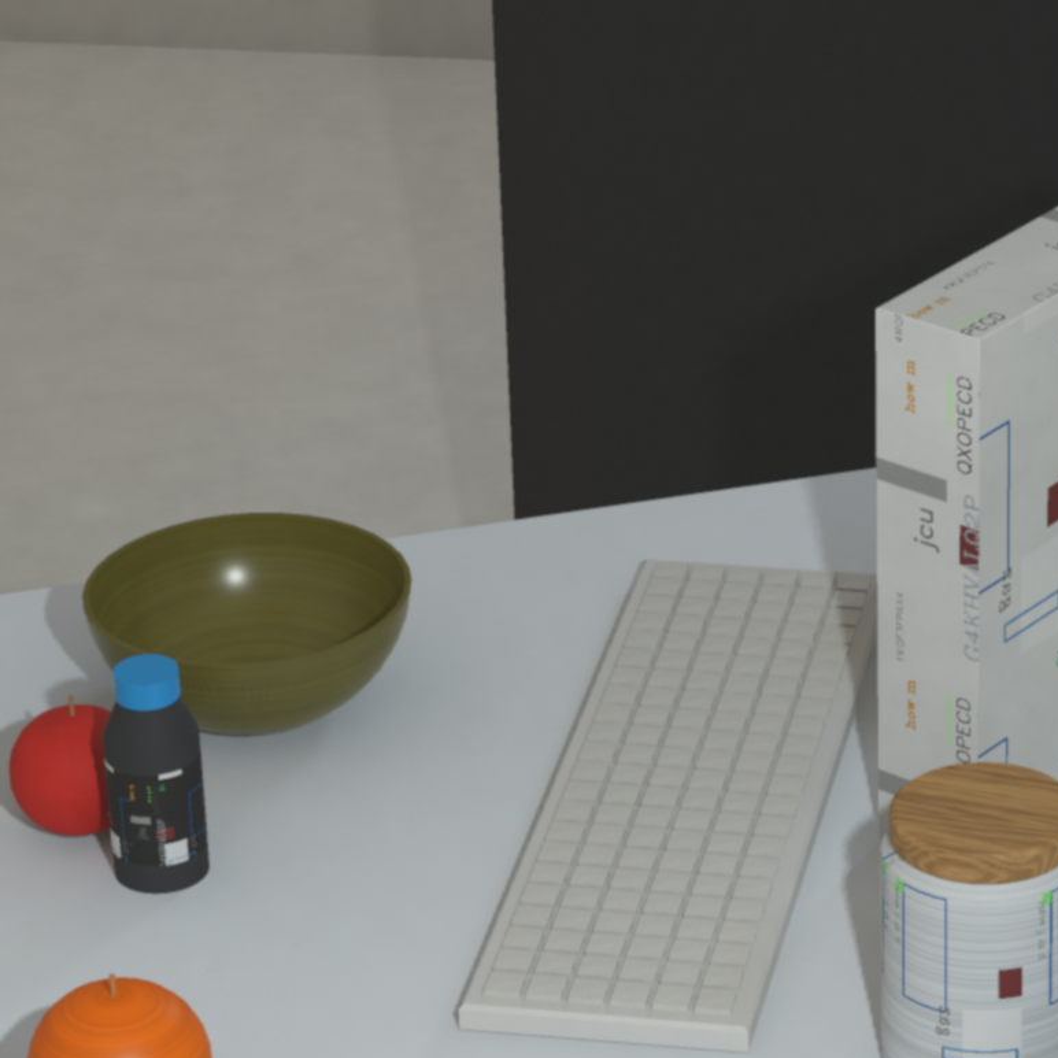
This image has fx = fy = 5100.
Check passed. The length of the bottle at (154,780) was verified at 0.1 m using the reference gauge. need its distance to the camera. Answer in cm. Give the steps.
Physical size: about 10.0 cm (your figure)
Opposite edges: (144, 656), (164, 892)
Size in the image = sqrt((164 - 144)^2 + (892 - 656)^2) = 237 px
Depth = focal length * physical size / size in the image = 5100 * 10.0 / 237 = 215.2 cm
